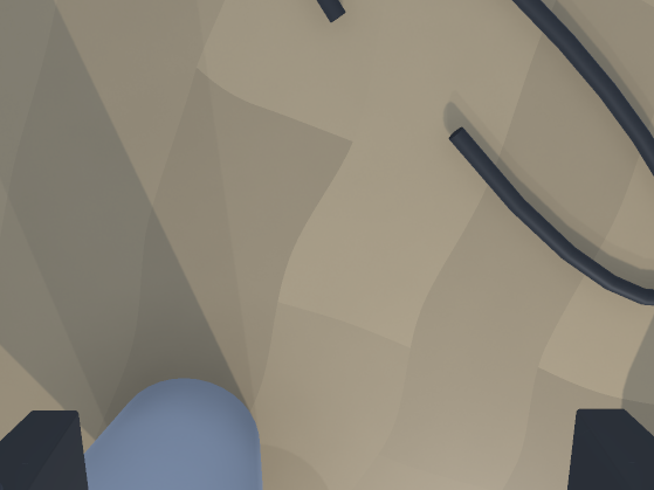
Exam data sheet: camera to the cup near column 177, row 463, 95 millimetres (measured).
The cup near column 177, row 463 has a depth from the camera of 95 millimetres.
